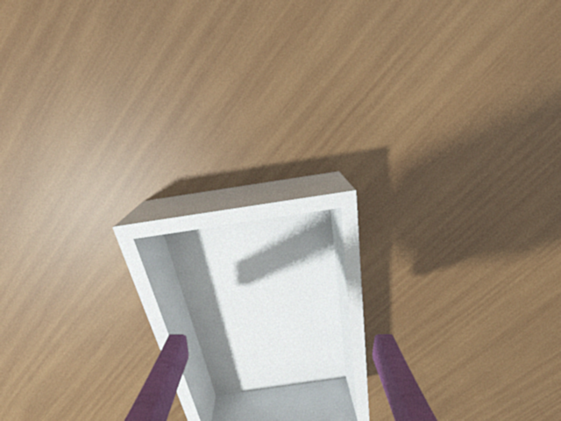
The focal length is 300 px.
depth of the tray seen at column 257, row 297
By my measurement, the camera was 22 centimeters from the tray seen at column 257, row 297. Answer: 22 centimeters
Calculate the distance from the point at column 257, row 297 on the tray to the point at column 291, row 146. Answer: roughly 11.2 centimeters
